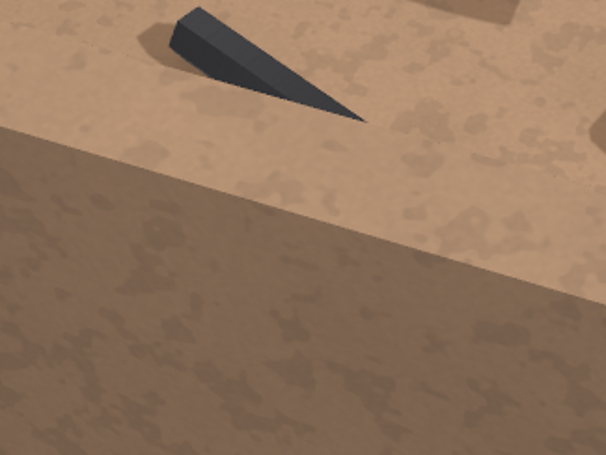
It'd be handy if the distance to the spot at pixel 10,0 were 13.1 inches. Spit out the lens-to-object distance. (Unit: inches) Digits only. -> 11.1
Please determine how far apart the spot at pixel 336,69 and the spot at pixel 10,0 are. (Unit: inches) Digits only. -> 1.6
